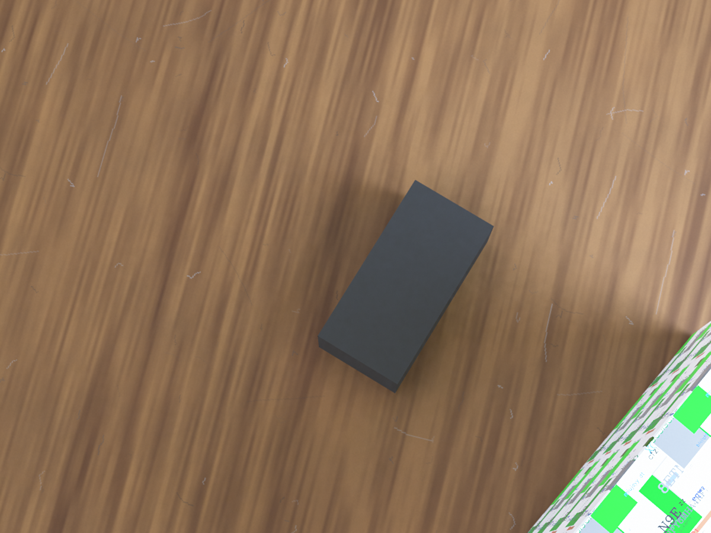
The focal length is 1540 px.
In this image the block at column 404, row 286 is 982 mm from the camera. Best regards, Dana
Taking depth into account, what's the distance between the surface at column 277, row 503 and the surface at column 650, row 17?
419 mm
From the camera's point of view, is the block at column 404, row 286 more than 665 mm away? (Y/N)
Y
